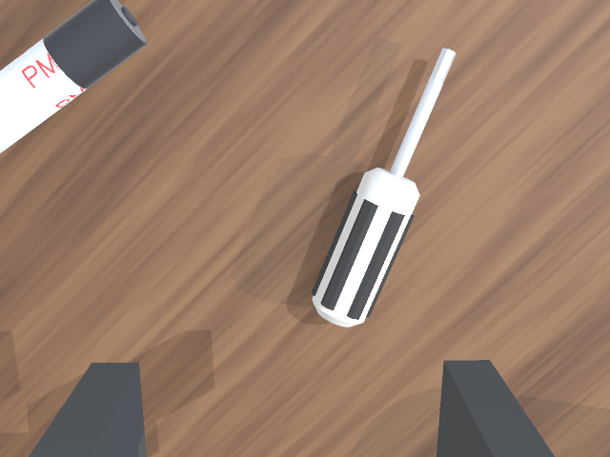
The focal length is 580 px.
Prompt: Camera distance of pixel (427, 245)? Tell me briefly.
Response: Somewhere near 20.4 centimeters.

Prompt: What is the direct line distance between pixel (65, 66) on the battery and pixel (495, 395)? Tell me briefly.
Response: roughly 14.3 centimeters

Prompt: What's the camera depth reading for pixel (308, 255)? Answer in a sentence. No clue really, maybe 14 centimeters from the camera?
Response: Its depth is about 20.3 centimeters.

